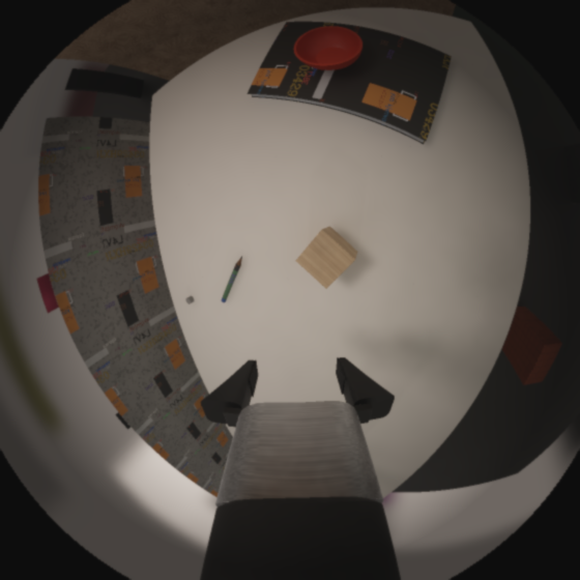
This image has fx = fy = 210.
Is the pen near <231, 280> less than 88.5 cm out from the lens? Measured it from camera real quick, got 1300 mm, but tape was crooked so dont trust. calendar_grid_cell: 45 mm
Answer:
yes
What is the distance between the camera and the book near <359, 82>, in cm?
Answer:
14.5
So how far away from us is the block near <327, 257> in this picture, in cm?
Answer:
21.5
